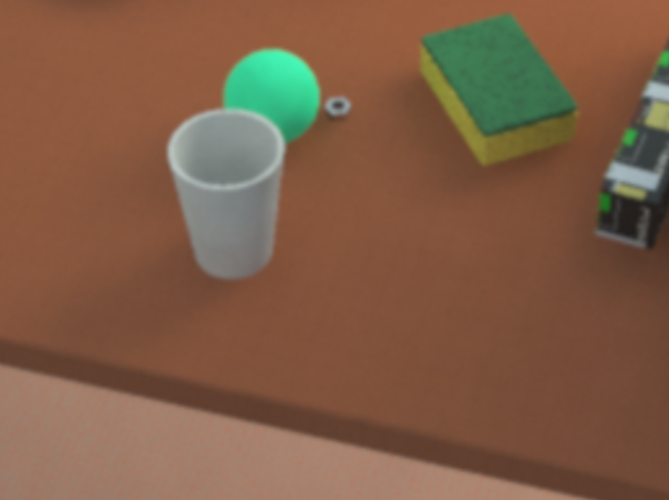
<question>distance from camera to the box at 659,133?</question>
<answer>roughly 129 centimetres</answer>
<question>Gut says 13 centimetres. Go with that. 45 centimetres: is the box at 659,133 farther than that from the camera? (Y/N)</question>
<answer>Y</answer>
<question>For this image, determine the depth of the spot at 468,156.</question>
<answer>roughly 134 centimetres</answer>
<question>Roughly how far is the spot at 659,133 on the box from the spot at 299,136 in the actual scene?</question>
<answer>roughly 25 centimetres</answer>
